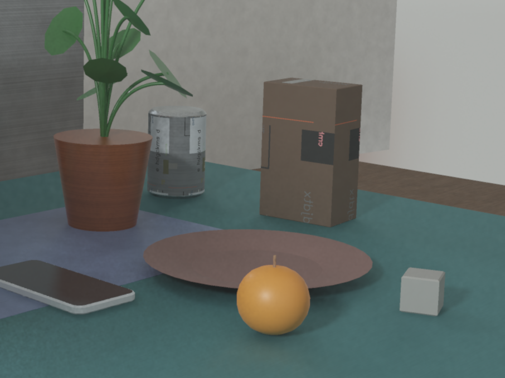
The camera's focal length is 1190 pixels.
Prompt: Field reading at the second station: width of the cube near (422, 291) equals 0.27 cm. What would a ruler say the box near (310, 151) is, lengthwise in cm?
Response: Roughly 16.7 cm.

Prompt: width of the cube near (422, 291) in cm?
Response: Roughly 3.8 cm. The 0.27 cm figure must have the wrong number or unit.

